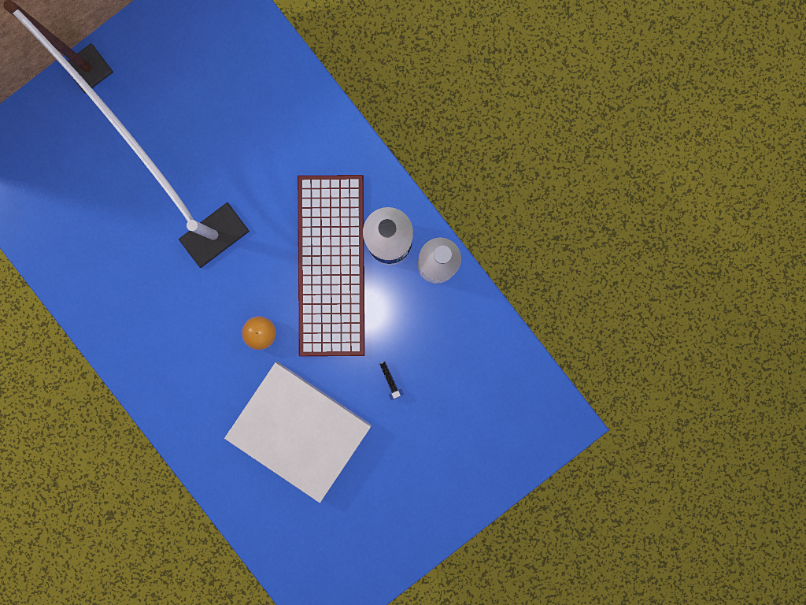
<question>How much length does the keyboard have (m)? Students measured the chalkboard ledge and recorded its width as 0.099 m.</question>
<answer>0.36</answer>
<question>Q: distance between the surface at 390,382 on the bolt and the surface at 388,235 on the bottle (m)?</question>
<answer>0.39</answer>
